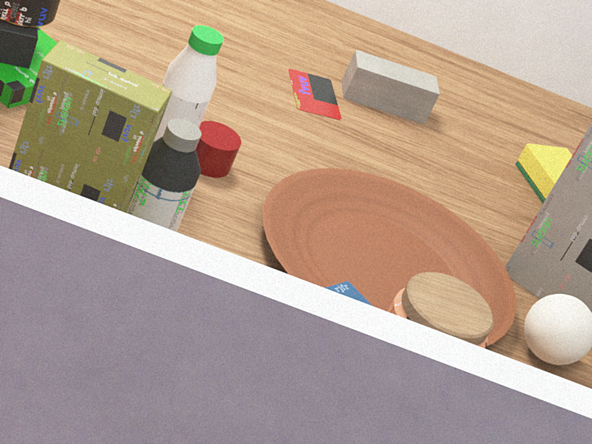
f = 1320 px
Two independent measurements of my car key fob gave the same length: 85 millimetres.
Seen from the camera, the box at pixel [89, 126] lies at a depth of 1033 millimetres.
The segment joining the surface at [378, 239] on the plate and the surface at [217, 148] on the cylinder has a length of 184 millimetres.
